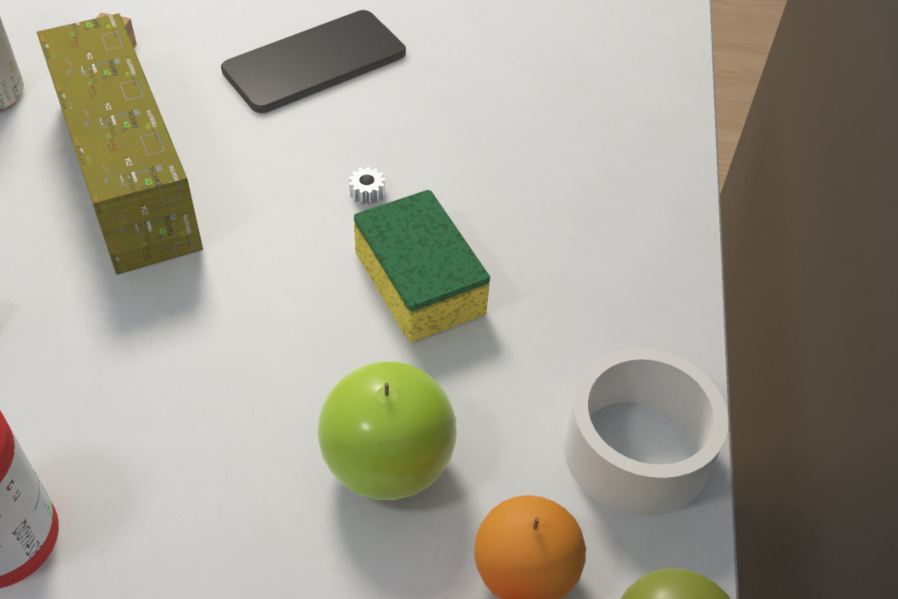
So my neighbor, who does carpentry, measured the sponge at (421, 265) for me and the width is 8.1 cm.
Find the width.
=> 8.1 cm
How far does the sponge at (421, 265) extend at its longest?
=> approximately 11.9 cm
